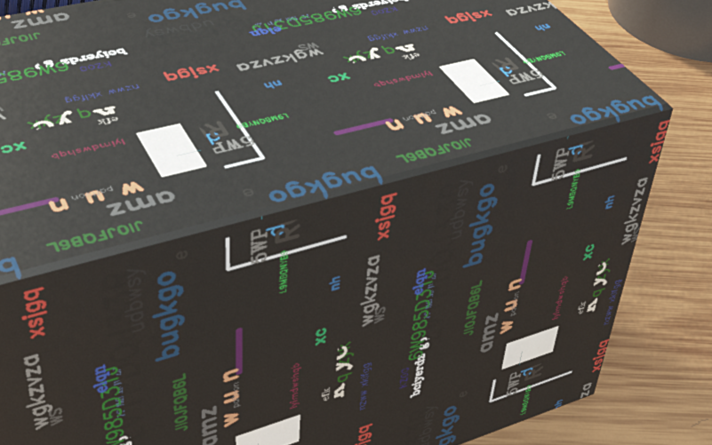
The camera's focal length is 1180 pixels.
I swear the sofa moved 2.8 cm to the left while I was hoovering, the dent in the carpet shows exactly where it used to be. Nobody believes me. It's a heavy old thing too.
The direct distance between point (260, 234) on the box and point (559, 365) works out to 8.5 cm.
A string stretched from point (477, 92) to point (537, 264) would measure 3.3 cm.
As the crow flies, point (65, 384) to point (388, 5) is 9.1 cm.
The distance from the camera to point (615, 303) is 22.8 cm.
